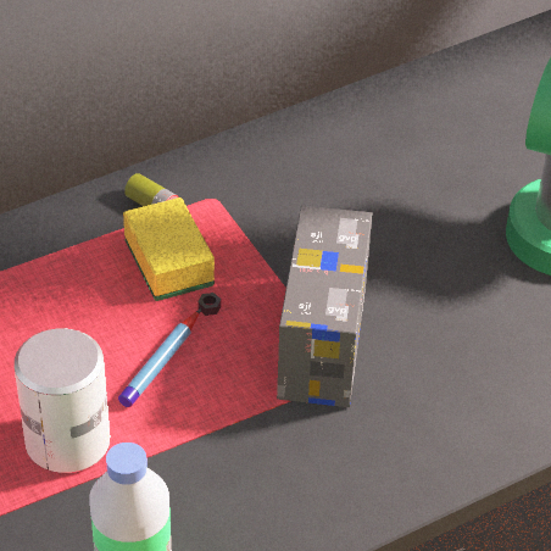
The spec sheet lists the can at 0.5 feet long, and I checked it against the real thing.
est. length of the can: 0.5 feet
